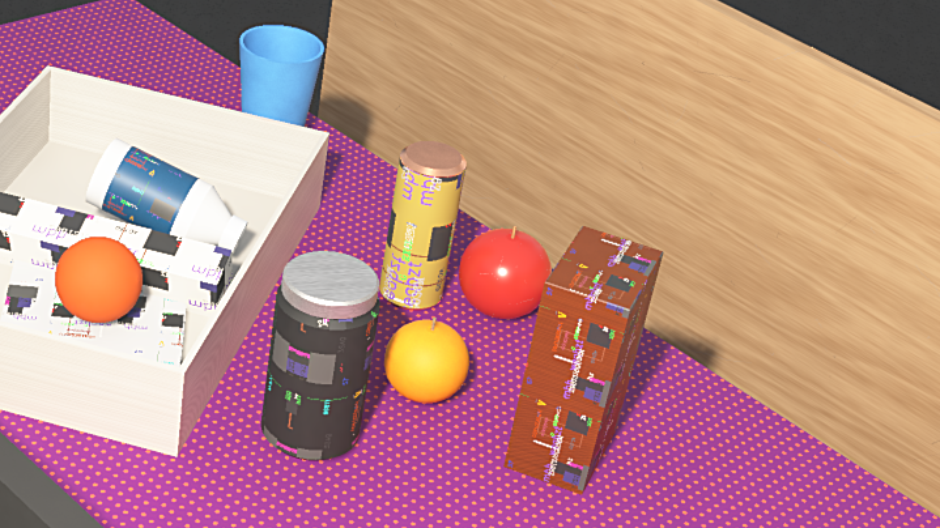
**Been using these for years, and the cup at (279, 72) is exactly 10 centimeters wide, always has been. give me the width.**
10 centimeters.

